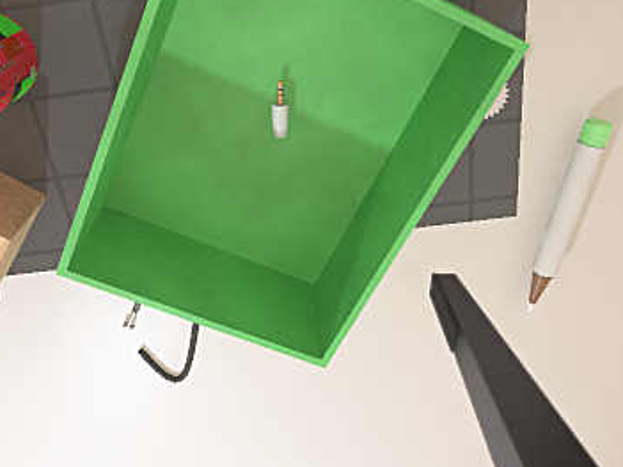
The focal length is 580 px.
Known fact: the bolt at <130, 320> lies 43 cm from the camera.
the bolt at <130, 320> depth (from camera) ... 43 cm
